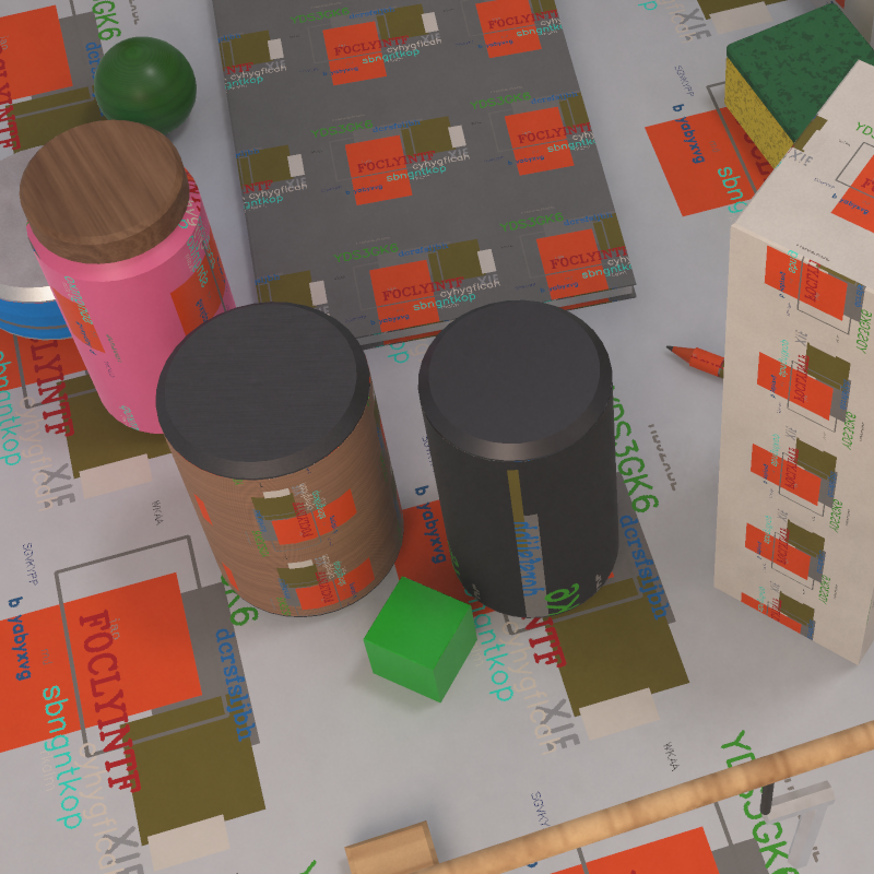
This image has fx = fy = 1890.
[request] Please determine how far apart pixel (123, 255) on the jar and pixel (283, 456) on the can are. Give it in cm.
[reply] 10 centimetres
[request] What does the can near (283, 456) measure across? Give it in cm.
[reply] 7 centimetres
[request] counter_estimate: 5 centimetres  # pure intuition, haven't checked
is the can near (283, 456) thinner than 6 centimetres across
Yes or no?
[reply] No
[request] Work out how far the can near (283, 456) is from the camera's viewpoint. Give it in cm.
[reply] 63 centimetres
